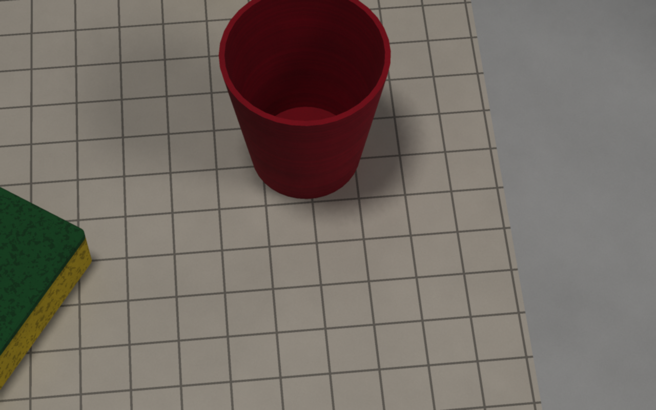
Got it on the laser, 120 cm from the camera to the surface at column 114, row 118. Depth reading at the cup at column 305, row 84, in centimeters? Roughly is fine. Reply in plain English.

That's 118 cm.

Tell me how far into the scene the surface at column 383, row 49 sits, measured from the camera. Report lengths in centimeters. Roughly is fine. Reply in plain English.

The camera is 108 cm from the surface at column 383, row 49.

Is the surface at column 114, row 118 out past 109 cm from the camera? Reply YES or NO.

YES

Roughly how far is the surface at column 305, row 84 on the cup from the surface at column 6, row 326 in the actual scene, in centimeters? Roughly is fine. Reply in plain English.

I get 30 cm.

